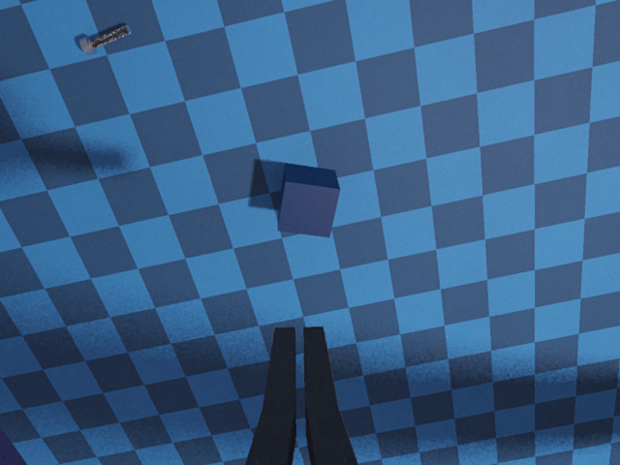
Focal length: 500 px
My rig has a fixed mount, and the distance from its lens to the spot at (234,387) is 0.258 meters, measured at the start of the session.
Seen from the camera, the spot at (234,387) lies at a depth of 0.258 meters.
